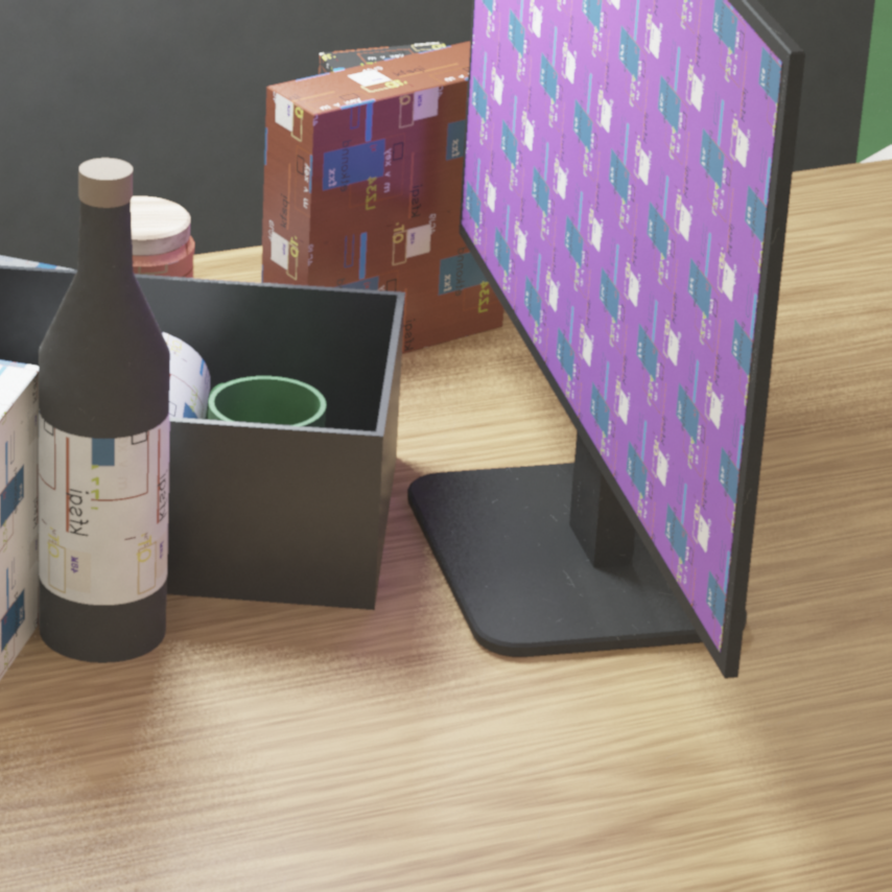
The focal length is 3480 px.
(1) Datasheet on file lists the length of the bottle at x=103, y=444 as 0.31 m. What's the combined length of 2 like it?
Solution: 0.62 m
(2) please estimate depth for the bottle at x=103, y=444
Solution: approximately 2.01 m
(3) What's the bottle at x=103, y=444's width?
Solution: approximately 0.08 m
